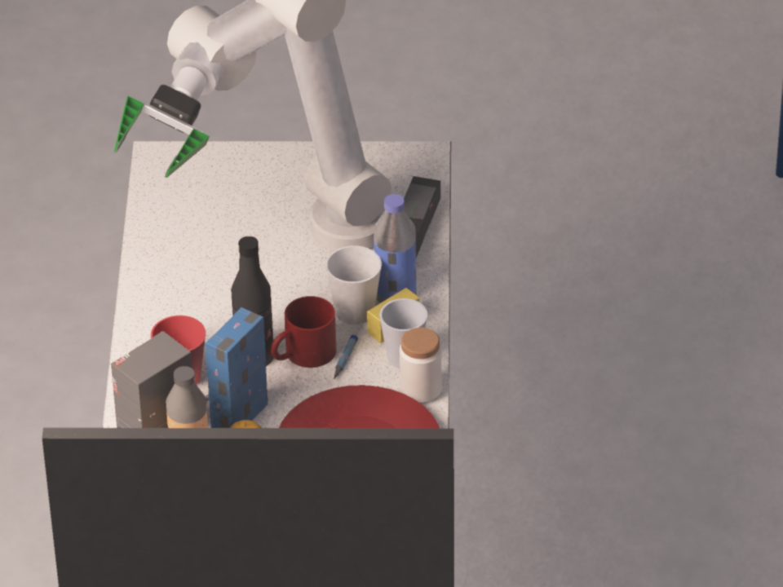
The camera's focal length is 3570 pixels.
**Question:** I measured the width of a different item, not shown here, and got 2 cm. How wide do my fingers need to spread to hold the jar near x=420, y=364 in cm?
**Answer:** 6cm

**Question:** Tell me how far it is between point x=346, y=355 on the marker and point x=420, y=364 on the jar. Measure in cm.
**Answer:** 17cm

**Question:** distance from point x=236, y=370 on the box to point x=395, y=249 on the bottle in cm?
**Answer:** 36cm

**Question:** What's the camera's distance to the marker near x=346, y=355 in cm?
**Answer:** 542cm

